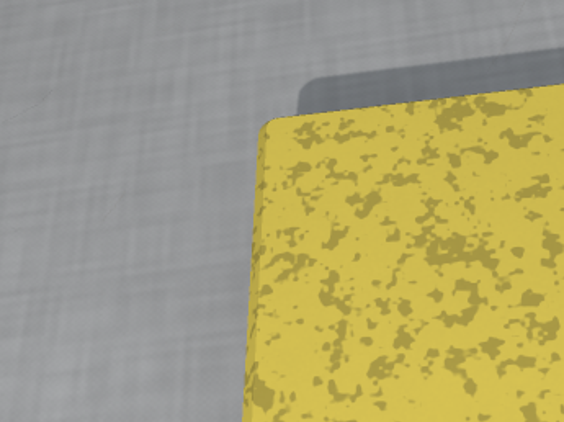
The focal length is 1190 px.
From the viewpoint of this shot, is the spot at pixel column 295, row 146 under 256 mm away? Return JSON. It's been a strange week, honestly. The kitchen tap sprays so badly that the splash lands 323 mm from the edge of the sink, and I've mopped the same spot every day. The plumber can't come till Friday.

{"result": true}

